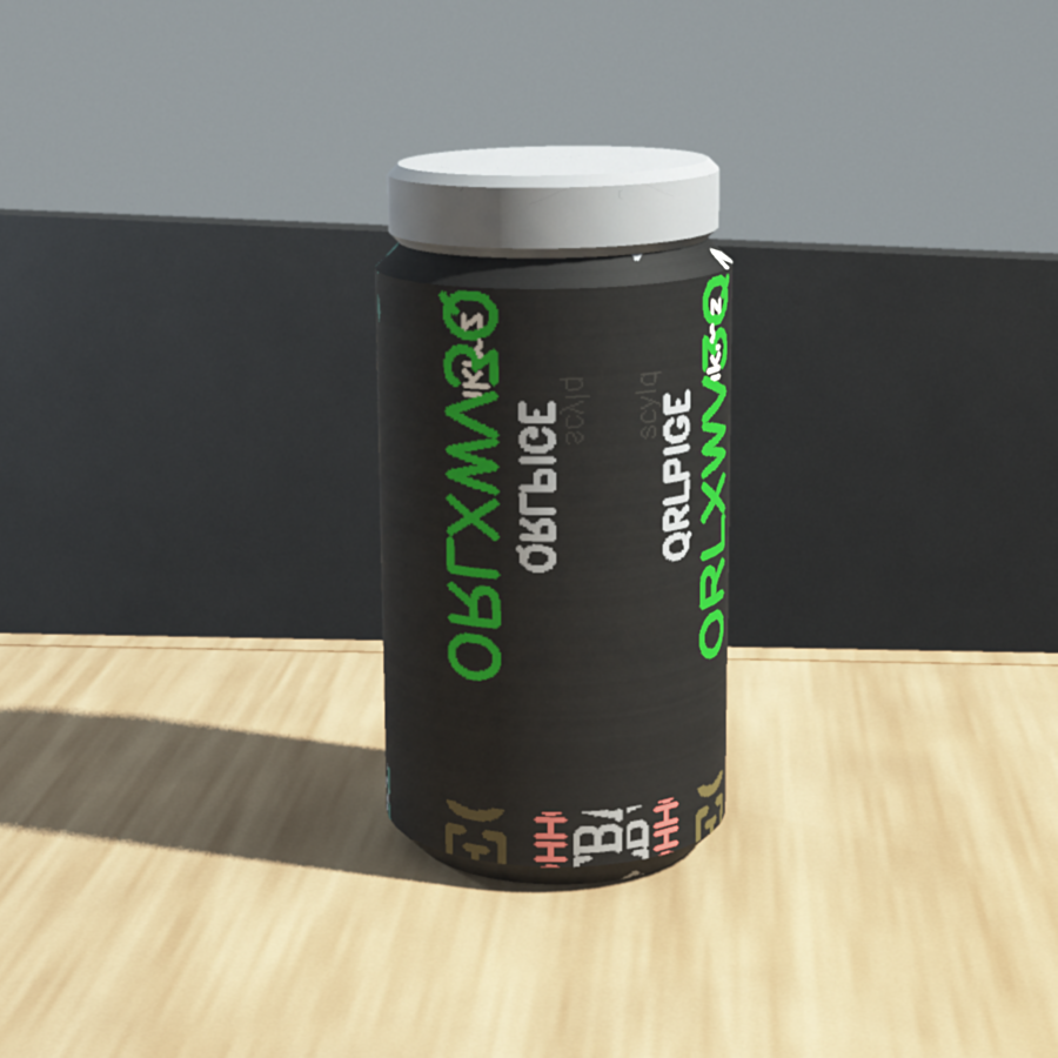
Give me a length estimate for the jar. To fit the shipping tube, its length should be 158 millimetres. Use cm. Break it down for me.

Distance ≈ 48.3 cm
Opposite edges: (553, 147), (553, 883)
Span in pixels = 883 − 147 = 736 px
Focal length ≈ 2480 px
Real span = distance × span in pixels / focal length = 48.3 × 736 / 2480 = 14.3 cm
